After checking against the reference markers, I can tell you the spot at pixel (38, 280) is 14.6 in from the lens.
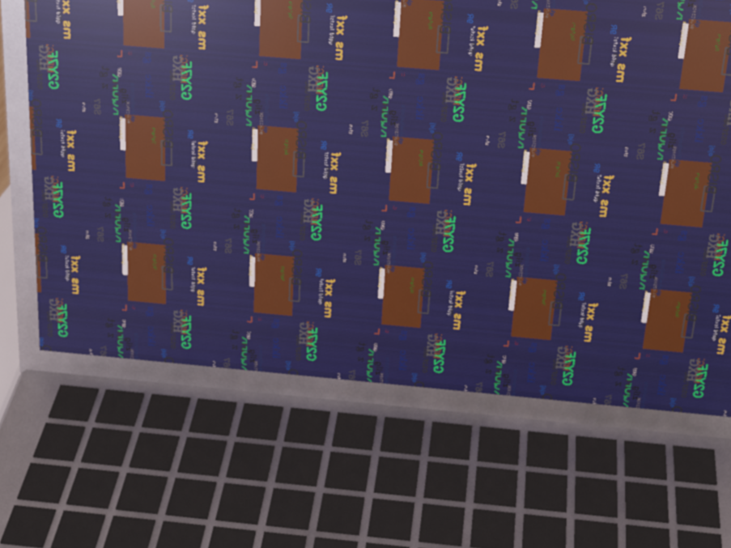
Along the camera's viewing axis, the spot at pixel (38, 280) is 14.6 in out.
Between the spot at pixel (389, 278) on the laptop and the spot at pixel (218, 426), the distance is 2.7 in.
